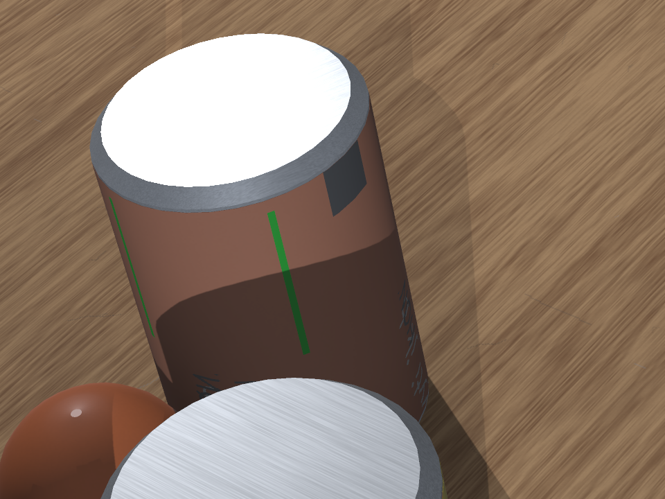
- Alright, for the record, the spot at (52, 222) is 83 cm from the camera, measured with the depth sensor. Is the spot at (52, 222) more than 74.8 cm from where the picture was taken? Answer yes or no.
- Yes
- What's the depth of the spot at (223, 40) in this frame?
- Seen from the camera, the spot at (223, 40) lies at a depth of 67.1 cm.
